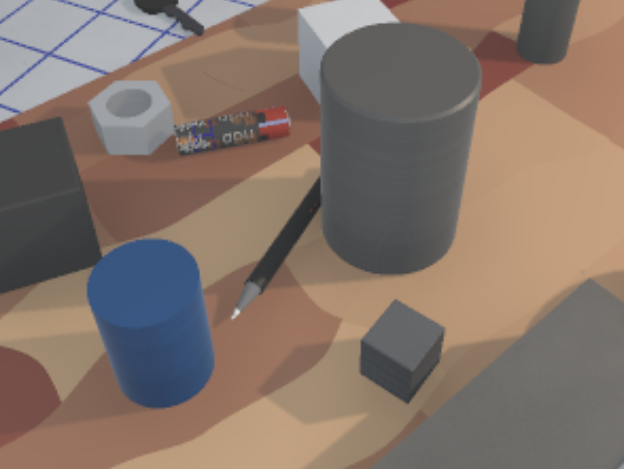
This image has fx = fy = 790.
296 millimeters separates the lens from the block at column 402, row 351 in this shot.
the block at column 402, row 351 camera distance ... 296 millimeters
